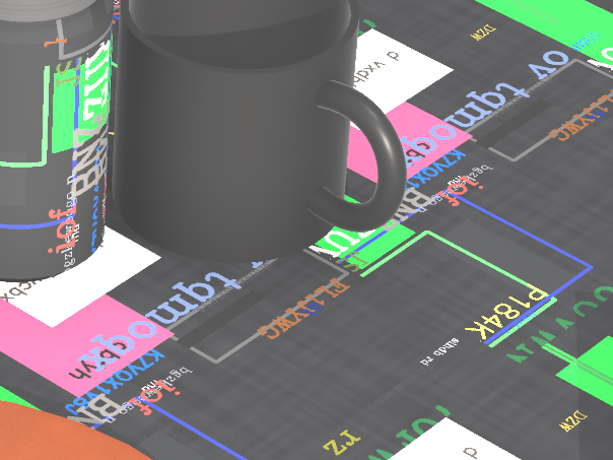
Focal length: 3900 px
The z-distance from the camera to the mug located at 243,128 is 1.31m.
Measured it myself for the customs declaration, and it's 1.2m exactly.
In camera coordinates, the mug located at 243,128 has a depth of 1.2m.
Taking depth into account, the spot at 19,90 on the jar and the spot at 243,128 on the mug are 0.08m apart.
